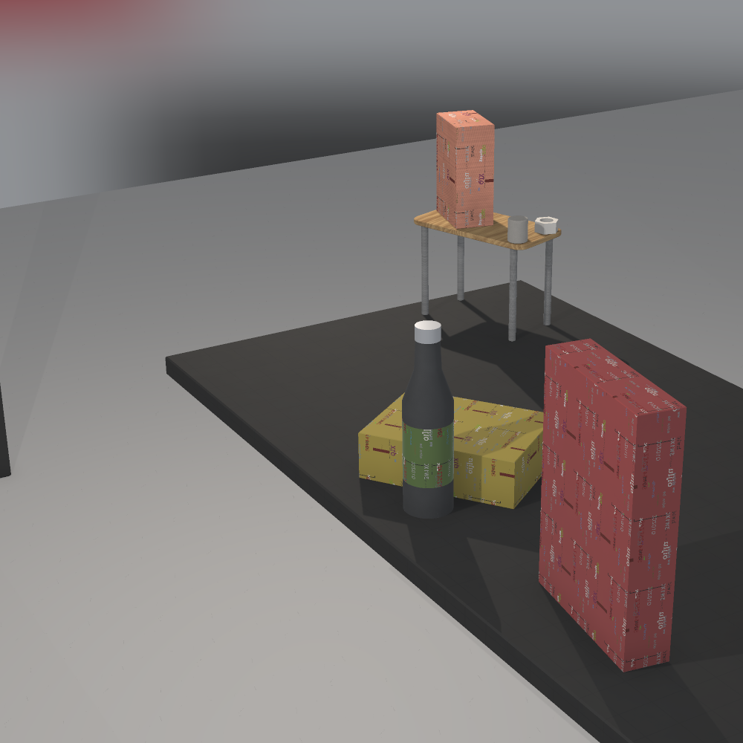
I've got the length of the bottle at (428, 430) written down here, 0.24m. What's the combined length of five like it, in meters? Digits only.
1.2
